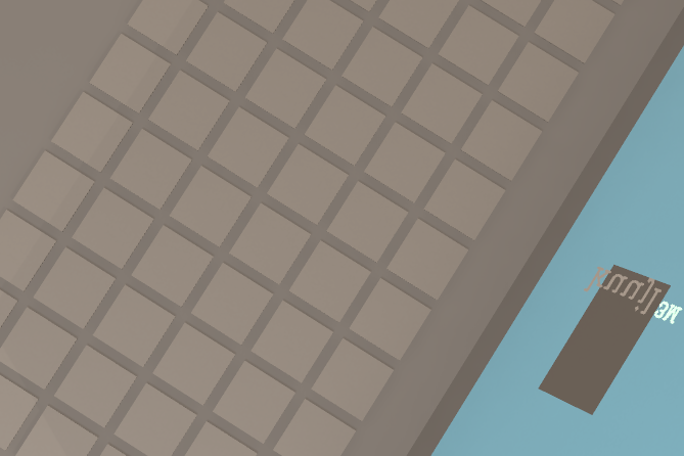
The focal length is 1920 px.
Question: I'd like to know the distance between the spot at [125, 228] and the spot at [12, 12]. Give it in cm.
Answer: They're about 6.7 centimeters apart.

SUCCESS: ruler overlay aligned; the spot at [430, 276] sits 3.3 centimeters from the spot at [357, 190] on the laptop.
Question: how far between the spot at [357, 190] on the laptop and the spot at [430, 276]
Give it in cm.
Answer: 3.3 centimeters

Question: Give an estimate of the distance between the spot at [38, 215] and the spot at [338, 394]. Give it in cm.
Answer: Straight line: 10.2 centimeters.

